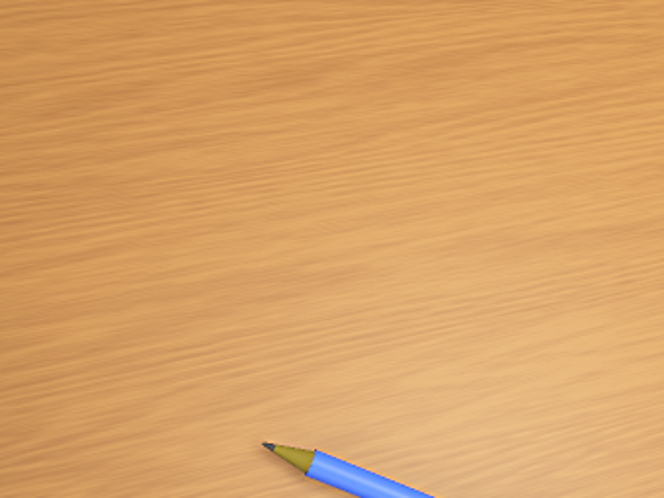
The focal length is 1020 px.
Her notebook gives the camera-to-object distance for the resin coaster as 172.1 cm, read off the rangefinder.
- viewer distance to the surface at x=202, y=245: 29.1 cm
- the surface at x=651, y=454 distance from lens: 29.7 cm
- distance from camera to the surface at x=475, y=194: 31.3 cm
